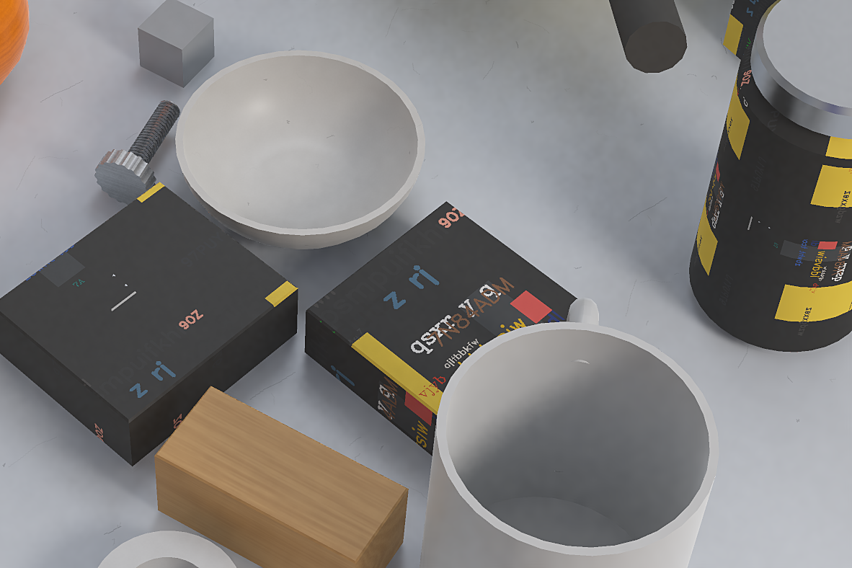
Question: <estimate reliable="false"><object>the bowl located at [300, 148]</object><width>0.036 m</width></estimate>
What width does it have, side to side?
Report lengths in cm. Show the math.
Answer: Distance from the camera ≈ 84.1 cm
Endpoints: (176, 149), (424, 149)
Span in the image = 424 - 176 = 248 px
Focal length ≈ 2110 px
Physical span = distance from the camera * span in the image / focal length = 84.1 * 248 / 2110 = 9.9 cm
